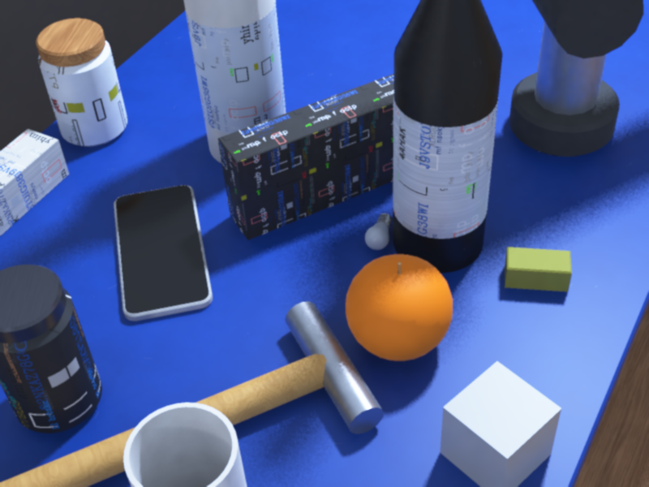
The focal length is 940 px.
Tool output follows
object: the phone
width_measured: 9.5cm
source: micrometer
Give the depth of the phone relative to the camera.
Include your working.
Physical size: about 9.5 cm (as stated)
Edge pixels: (119, 260), (202, 245)
Size in pixels = sqrt((202 - 119)^2 + (260 - 245)^2) = 84 px
Depth = focal length * physical size / size in pixels = 940 * 9.5 / 84 = 106.3 cm
